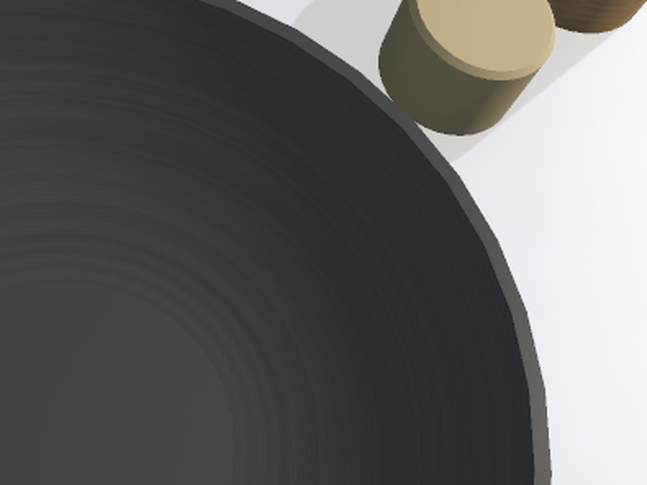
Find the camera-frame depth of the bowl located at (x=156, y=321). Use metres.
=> 0.181 m
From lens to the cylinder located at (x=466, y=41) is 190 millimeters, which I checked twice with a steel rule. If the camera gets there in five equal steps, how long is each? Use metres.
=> 0.038 m
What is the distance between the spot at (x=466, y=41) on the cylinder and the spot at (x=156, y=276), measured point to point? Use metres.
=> 0.081 m
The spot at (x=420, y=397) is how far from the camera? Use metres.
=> 0.163 m
